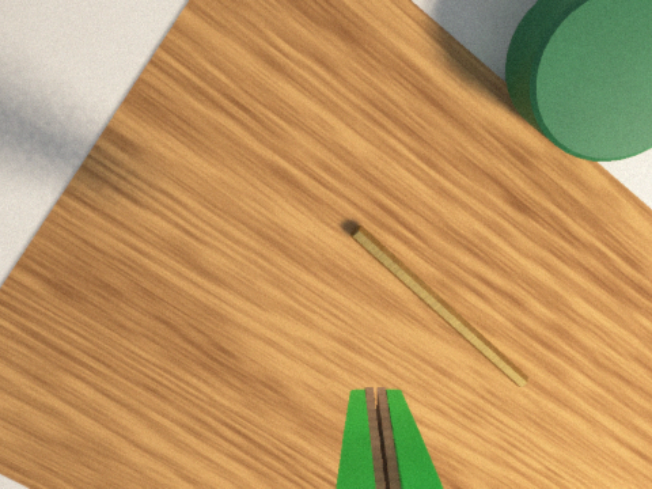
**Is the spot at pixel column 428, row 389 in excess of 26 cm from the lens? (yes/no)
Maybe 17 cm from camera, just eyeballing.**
No

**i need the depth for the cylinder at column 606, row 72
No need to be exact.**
It's roughly 16 cm from the lens.

